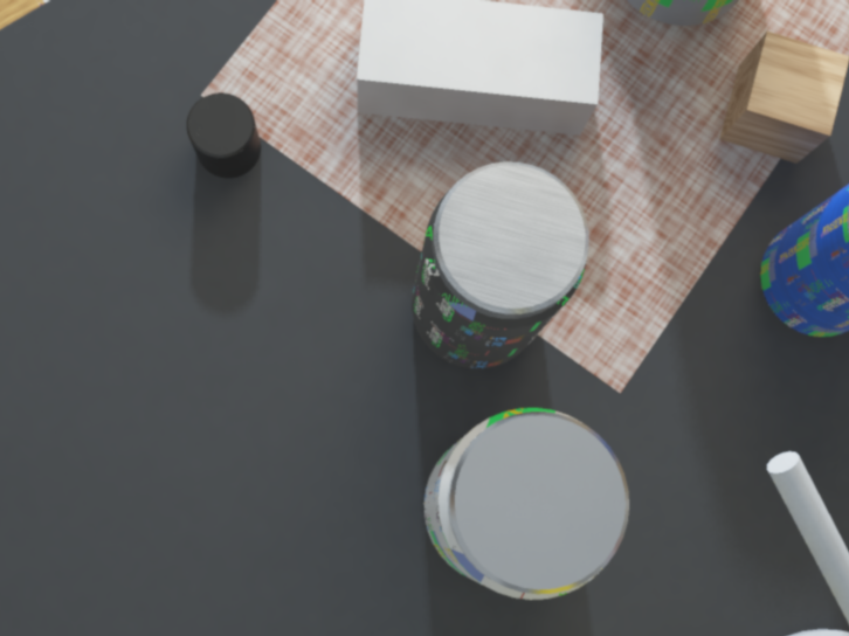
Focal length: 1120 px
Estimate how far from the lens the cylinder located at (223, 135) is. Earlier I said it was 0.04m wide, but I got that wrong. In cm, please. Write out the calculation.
Physical size ≈ 3.3 cm
Endpoints: (194, 145), (255, 125)
Size in the image = sqrt((255 - 194)^2 + (145 - 125)^2) = 64 px
Distance from the camera = focal length * physical size / size in the image = 1120 * 3.3 / 64 = 57.8 cm
